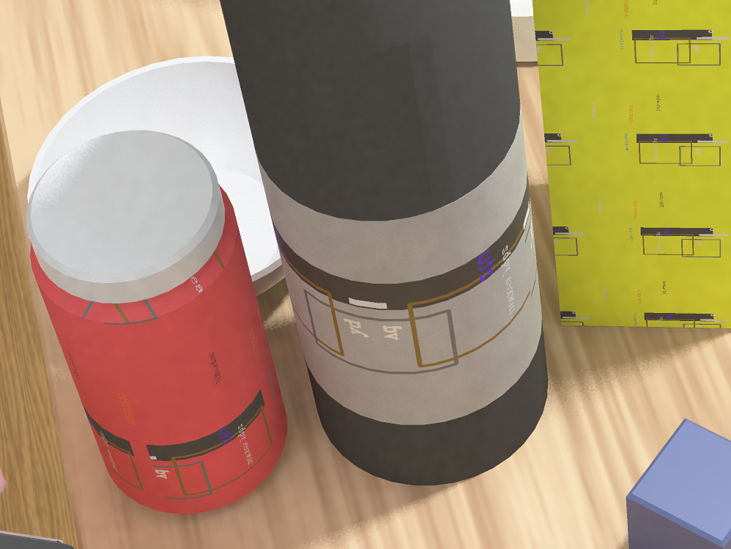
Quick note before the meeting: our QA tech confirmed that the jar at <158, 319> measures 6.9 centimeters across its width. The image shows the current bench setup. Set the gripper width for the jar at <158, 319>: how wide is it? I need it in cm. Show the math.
Real span ≈ 6.9 cm (your figure)
No estimate is needed, so the answer is 6.9 cm.
